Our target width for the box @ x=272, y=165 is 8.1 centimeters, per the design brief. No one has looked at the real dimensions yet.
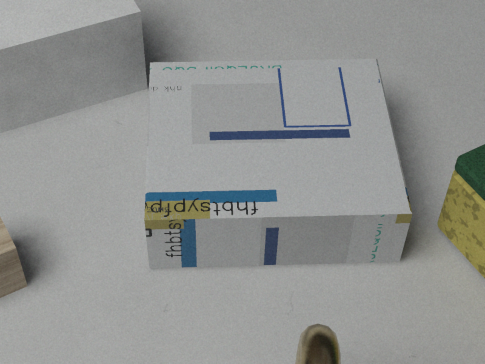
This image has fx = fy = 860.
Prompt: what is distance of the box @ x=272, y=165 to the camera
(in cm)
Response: 30.3 centimeters

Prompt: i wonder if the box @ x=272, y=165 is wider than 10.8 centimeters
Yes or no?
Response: No

